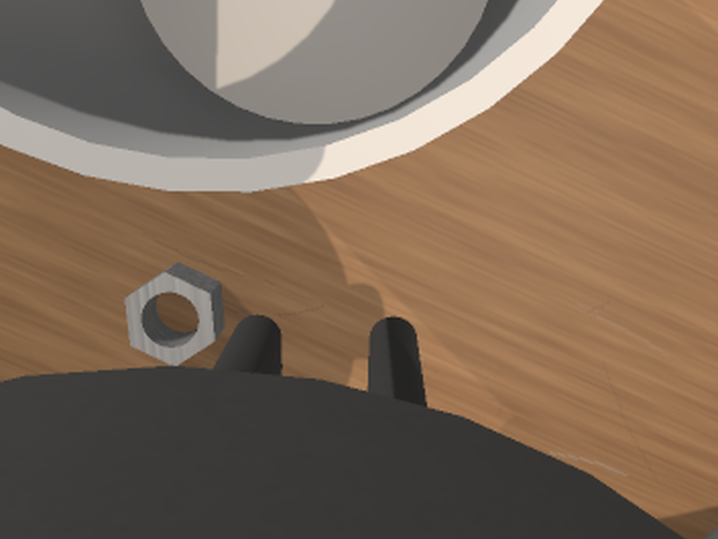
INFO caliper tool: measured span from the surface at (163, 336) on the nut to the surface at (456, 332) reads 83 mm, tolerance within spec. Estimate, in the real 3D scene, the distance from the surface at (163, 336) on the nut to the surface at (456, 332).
Straight line: 83 mm.

